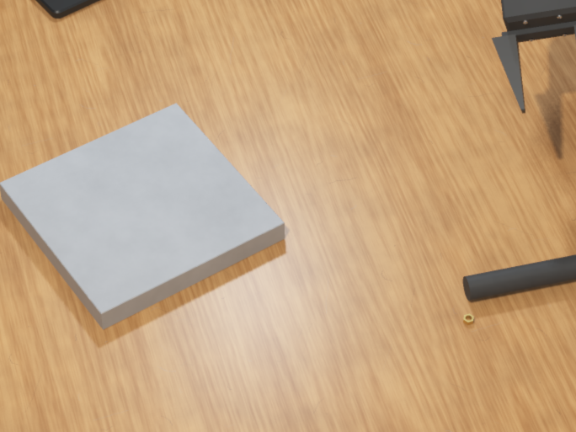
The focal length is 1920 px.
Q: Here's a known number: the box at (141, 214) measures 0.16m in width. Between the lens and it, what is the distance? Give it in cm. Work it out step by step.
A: True size = 16.0 cm (given)
Opposite edges: (47, 258), (232, 165)
Apparent size = √((232 - 47)² + (258 - 165)²) = 207 px
Distance from the camera = focal length · true size / apparent size = 1920 · 16.0 / 207 = 148.4 cm
